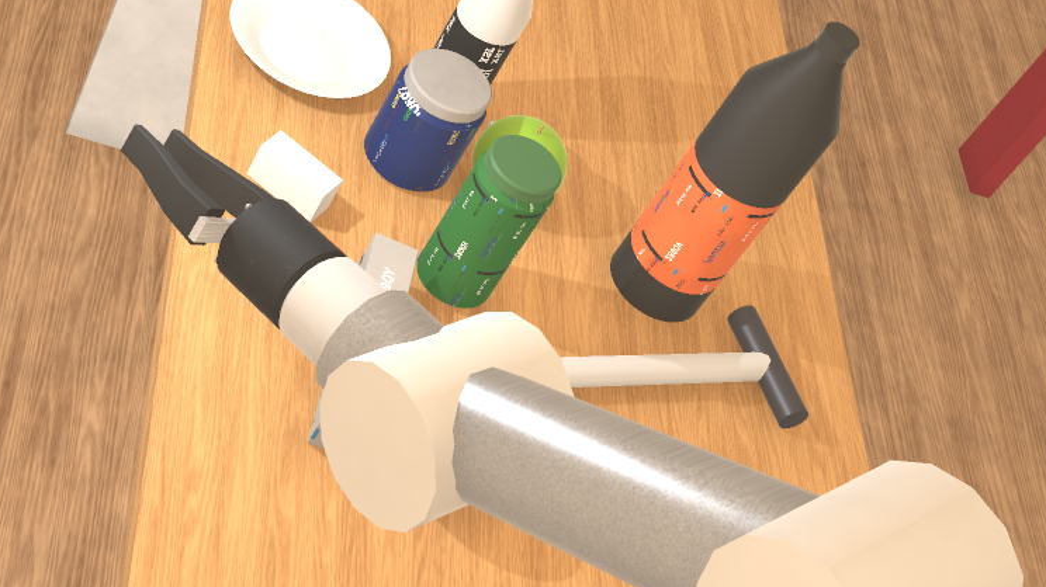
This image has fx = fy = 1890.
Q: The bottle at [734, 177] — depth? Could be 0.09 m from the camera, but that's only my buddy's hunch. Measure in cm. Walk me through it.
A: True size ≈ 8.4 cm
Edge pixels: (700, 135), (783, 200)
Size in the image = √((783 − 700)² + (200 − 135)²) = 105 px
Depth = focal length × true size ÷ size in the image = 1890 × 8.4 ÷ 105 = 151.2 cm
